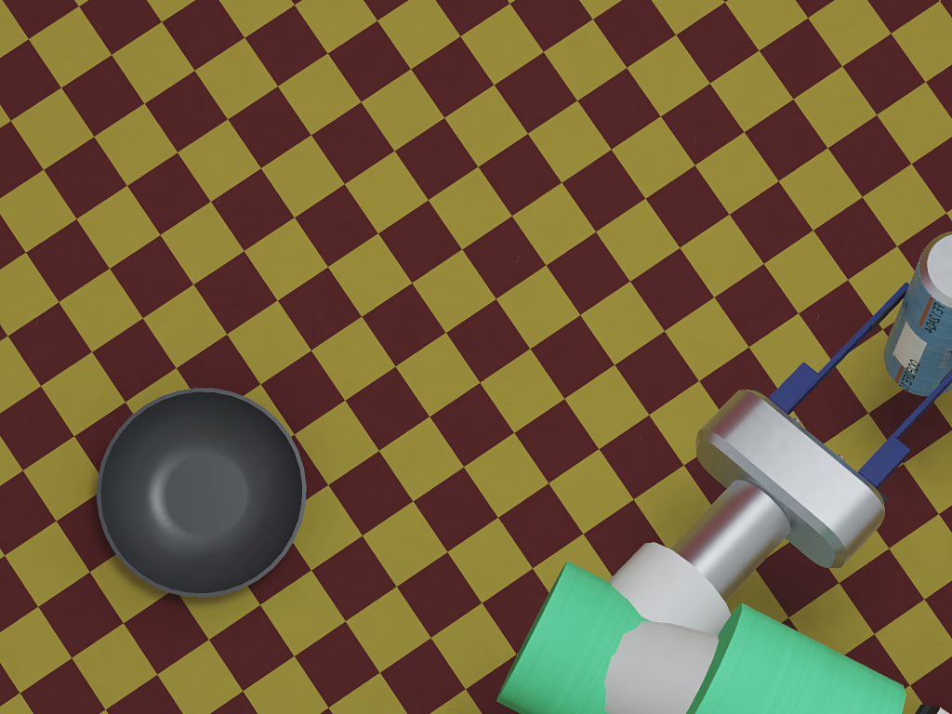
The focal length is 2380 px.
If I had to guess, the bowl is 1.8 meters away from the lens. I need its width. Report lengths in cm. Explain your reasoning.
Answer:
Depth ≈ 177.2 cm
Endpoints: (97, 492), (305, 492)
Size in pixels = 305 - 97 = 208 px
Physical size = depth · size in pixels / focal length = 177.2 · 208 / 2380 = 15.5 cm
